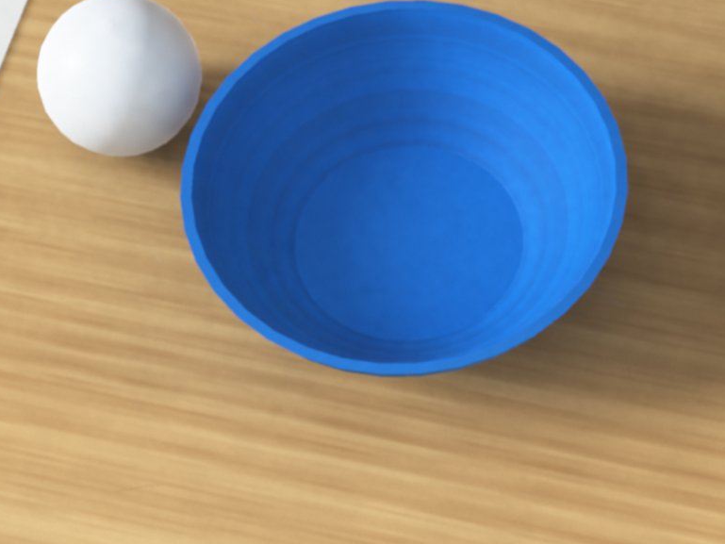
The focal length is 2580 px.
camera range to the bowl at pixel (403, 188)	28 in
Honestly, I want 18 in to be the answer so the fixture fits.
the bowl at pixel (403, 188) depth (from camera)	28 in
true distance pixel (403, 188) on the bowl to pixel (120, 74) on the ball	3 in
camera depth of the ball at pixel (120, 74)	28 in
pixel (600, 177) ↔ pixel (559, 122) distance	1 in
